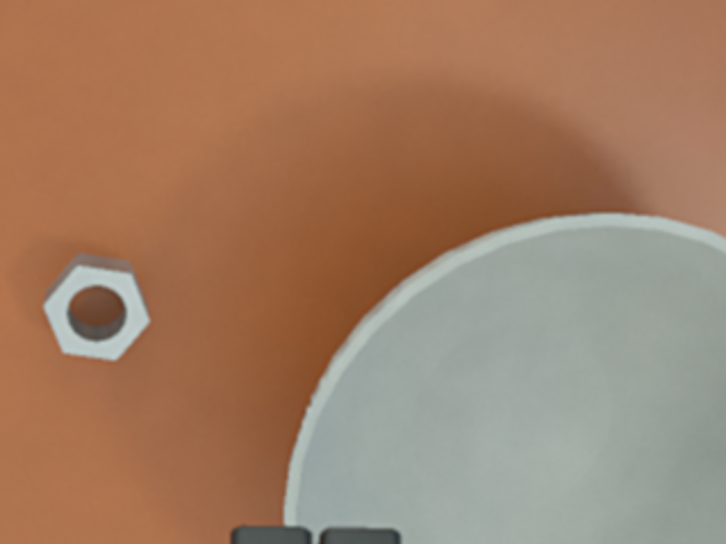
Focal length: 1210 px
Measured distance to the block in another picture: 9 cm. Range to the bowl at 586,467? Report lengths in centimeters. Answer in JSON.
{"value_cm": 39.1}
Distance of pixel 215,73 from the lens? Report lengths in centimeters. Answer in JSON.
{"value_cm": 33.4}
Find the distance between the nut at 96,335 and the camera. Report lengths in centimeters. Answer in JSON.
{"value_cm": 34}
